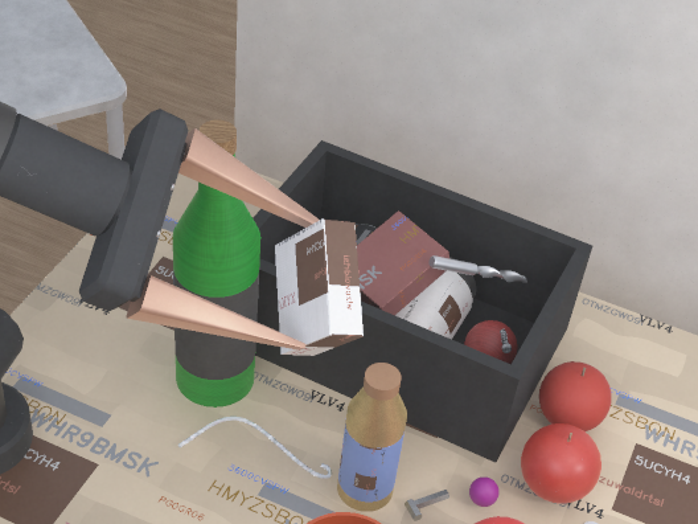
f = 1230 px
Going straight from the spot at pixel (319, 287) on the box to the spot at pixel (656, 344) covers 22.4in.
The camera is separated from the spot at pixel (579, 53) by 53.2in.
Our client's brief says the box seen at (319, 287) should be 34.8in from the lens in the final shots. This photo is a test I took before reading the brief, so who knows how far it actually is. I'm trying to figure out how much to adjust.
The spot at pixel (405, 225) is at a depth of 46.9in.
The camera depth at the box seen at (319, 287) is 32.5in.
